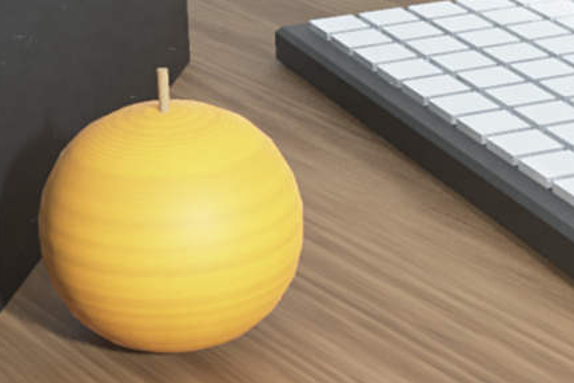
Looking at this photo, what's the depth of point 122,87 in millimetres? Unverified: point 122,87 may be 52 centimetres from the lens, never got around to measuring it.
564 mm
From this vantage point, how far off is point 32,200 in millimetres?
482 mm
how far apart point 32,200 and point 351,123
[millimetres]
138 mm
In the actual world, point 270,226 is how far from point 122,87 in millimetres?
163 mm
